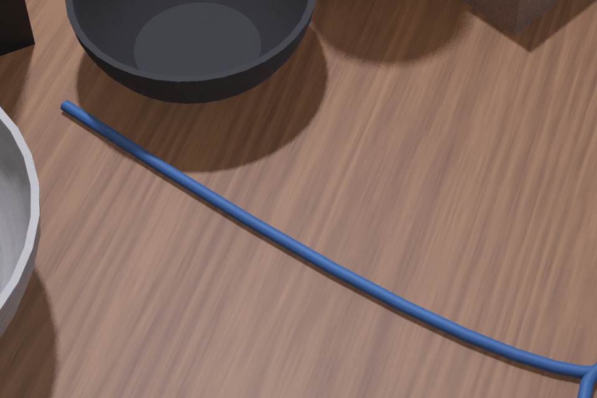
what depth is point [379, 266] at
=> 56.4 cm.
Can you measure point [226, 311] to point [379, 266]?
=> 6.2 cm.
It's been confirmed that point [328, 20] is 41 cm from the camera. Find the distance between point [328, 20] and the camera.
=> 41 cm.
